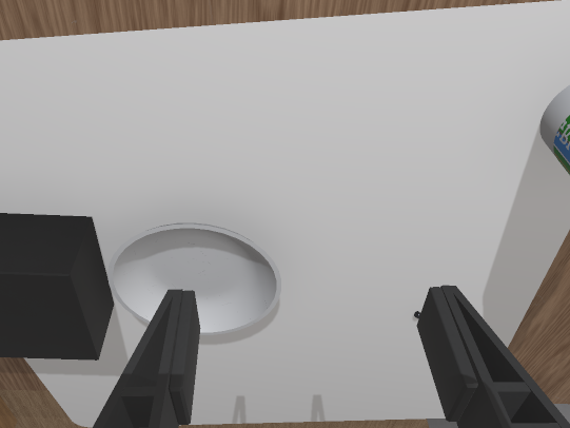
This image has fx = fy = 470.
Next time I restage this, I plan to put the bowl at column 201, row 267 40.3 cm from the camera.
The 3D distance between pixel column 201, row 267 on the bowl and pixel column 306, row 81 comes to 13.4 cm.
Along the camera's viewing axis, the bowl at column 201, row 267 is 29 cm out.
